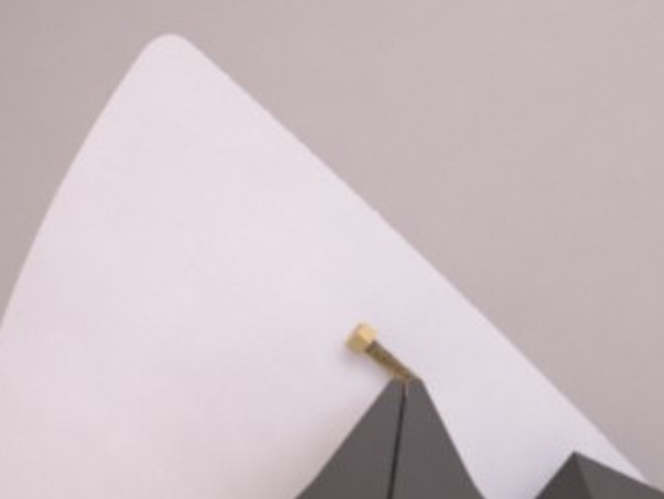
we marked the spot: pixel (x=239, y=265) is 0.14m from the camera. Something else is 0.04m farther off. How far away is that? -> Going by the figure you gave, it's 0.18m.
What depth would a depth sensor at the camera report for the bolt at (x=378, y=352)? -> Seen from the camera, the bolt at (x=378, y=352) lies at a depth of 0.132m.
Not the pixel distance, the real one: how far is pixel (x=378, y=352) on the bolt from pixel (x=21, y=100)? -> A straight line from pixel (x=378, y=352) on the bolt to pixel (x=21, y=100) would be 0.139m long.
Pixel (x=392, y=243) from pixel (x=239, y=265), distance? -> Taking depth into account, pixel (x=392, y=243) and pixel (x=239, y=265) are 0.043m apart.
